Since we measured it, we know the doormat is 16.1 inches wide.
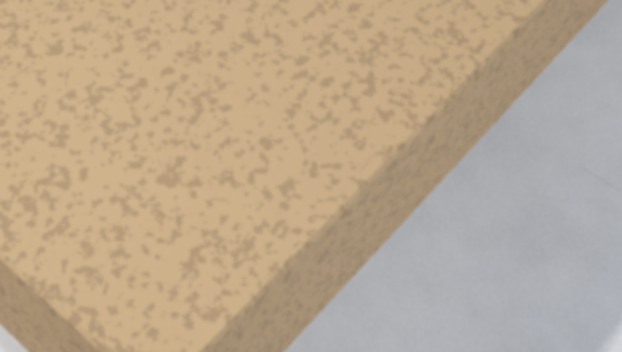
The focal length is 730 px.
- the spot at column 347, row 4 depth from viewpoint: 6.5 inches
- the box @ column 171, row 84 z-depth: 5.7 inches
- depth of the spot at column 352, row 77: 6 inches
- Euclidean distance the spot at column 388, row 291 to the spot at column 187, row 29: 3.5 inches
